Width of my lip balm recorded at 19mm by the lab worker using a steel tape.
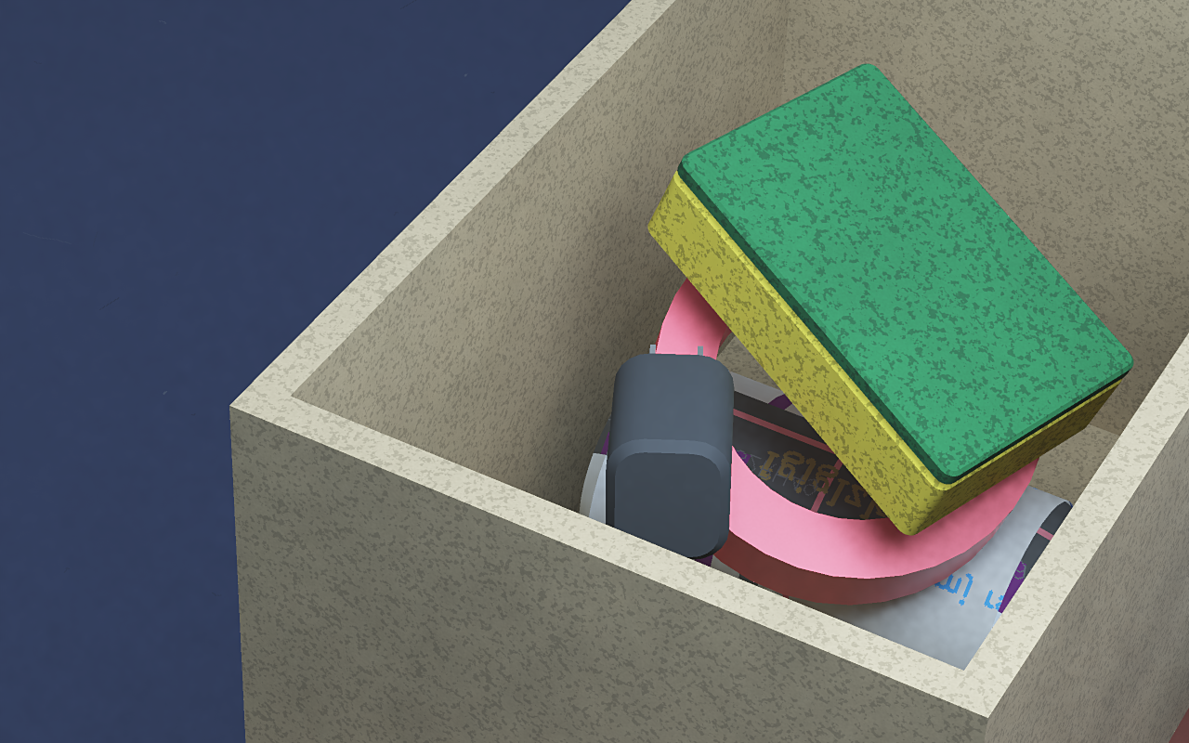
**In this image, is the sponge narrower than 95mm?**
Yep

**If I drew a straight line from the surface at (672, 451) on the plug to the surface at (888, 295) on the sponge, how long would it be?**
About 78mm

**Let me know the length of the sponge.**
About 117mm

